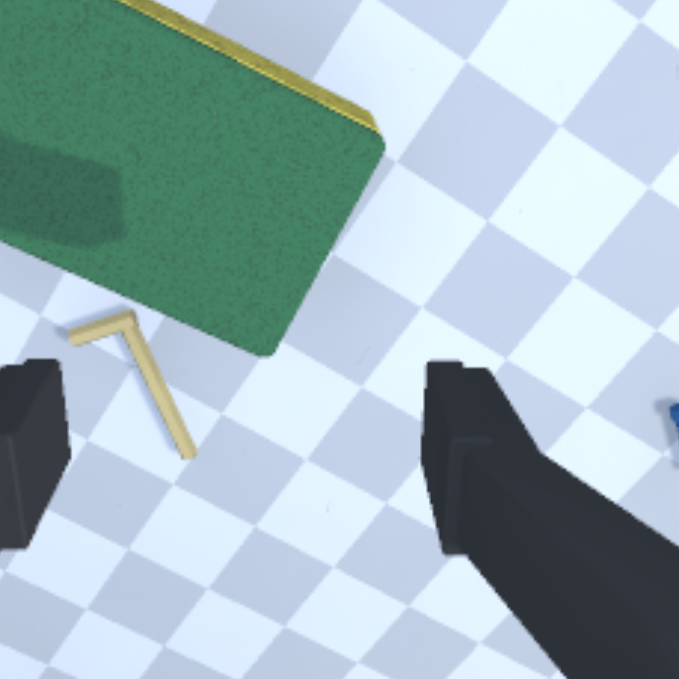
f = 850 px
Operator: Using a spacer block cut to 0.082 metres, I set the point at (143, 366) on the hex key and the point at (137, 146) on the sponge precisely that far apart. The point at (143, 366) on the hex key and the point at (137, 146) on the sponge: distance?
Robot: It's 0.082 metres, as stated.
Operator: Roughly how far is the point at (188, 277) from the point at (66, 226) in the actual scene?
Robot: 0.033 metres
